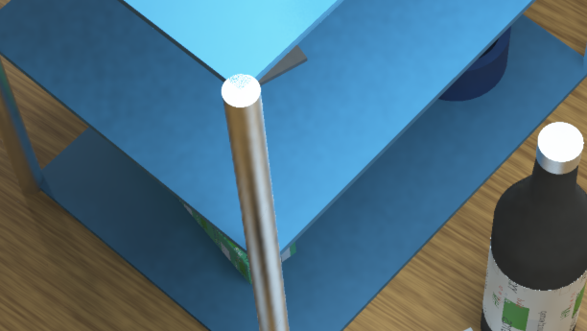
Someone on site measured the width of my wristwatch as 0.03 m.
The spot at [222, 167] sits 1.21 m from the camera.
